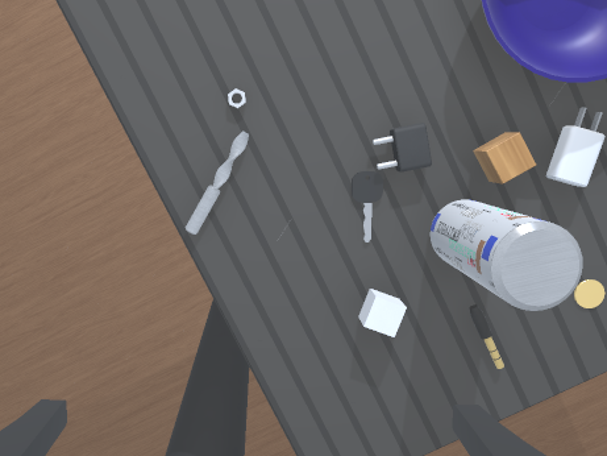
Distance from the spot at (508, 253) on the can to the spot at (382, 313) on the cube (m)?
0.137 meters

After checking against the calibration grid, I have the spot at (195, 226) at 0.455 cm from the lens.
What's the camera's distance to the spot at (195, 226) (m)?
About 0.455 meters, going by the photo. Is 0.455 cm a typo?

